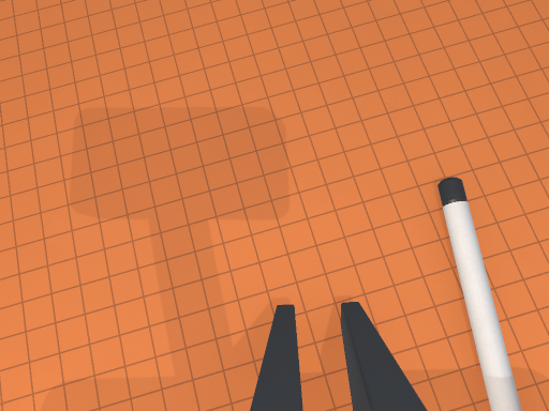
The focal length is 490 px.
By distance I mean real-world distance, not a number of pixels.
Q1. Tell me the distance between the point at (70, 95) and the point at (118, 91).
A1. 18 millimetres

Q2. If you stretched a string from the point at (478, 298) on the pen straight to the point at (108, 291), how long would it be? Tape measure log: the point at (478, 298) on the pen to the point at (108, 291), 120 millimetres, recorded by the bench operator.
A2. 120 millimetres

